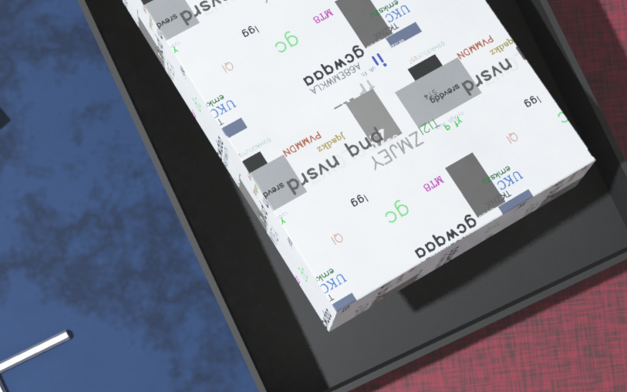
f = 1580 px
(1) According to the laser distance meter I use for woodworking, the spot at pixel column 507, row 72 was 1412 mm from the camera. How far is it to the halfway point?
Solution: 706 mm
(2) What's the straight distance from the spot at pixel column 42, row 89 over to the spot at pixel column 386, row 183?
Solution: roughly 397 mm
